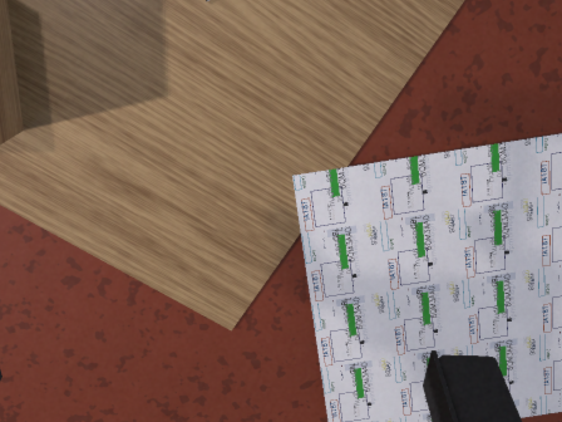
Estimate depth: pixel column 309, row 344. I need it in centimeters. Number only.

42

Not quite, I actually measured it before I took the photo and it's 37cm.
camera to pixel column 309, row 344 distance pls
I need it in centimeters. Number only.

37

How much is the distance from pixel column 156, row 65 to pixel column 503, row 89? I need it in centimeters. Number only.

18.6

